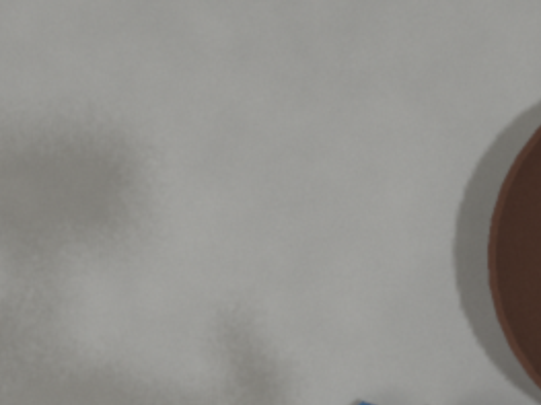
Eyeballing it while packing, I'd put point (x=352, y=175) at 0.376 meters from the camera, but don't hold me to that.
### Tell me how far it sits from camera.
0.422 meters

